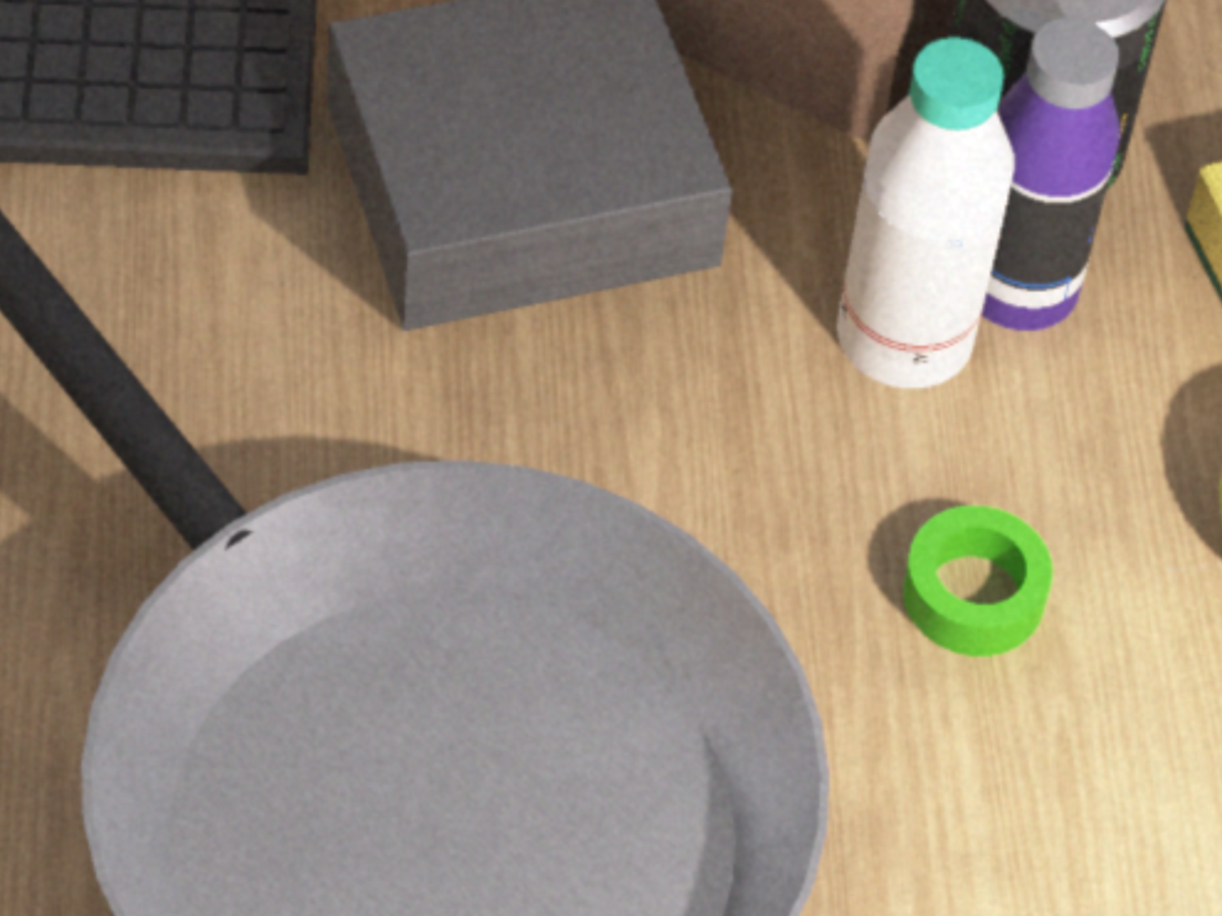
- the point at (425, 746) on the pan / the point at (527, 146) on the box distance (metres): 0.23
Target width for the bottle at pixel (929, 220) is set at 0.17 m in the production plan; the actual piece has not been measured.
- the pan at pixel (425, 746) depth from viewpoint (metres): 1.43
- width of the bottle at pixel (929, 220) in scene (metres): 0.05
